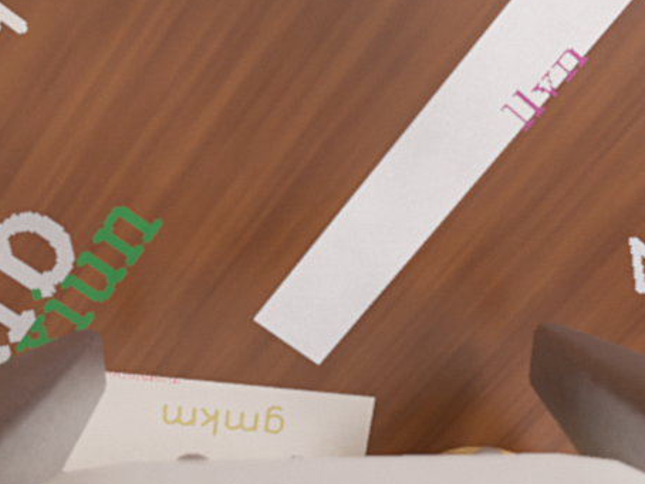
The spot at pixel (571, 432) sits 4.2 in from the camera.
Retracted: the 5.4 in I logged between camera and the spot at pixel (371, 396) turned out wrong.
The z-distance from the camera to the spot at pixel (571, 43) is 4.8 in.
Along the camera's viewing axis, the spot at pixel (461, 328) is 5.5 in out.
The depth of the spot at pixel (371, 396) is 5.7 in.
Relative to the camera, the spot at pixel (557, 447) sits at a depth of 6 in.
